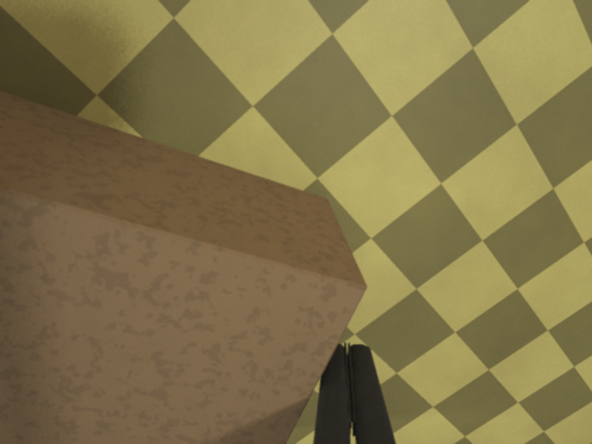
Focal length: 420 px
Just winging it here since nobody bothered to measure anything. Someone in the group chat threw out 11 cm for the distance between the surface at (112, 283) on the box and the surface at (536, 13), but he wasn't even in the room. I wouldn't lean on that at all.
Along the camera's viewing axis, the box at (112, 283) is 10.1 cm out.
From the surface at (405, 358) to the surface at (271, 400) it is 10.8 cm.
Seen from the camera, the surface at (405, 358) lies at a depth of 20.9 cm.
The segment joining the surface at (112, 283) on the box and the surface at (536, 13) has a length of 16.2 cm.
